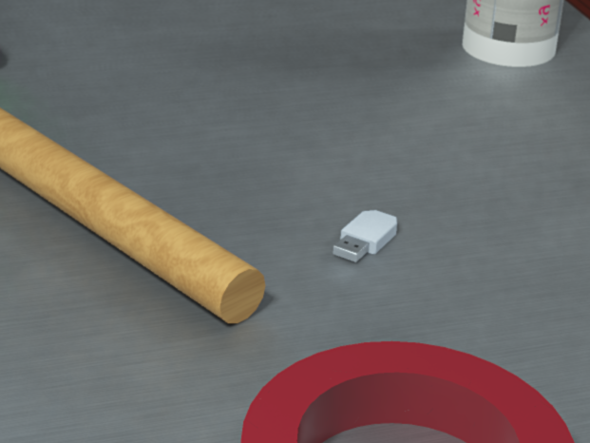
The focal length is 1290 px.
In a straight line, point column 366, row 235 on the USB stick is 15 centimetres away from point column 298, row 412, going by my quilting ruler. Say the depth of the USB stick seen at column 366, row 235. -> 58.4 centimetres
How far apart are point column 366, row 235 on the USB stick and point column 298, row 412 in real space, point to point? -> 15 centimetres
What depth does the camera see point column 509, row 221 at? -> 61.3 centimetres
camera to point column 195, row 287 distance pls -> 52.9 centimetres
